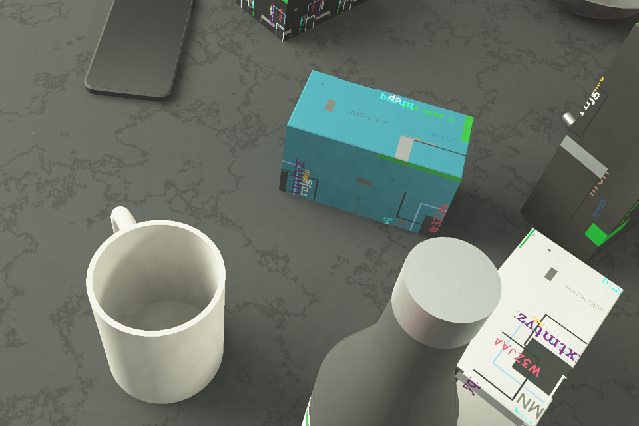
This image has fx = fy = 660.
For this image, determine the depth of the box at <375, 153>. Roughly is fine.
44 centimeters

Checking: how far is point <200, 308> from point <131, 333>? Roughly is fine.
11 centimeters

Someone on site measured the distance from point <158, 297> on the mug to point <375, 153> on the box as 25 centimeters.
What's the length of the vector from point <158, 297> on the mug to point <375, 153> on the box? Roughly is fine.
25 centimeters

